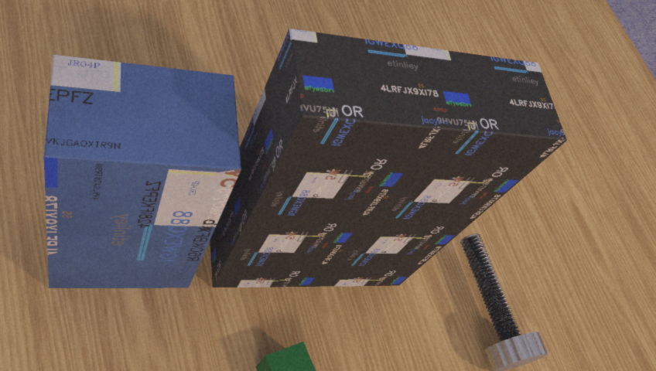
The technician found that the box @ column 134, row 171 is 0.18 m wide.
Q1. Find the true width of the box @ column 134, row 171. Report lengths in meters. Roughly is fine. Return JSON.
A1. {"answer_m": 0.18}

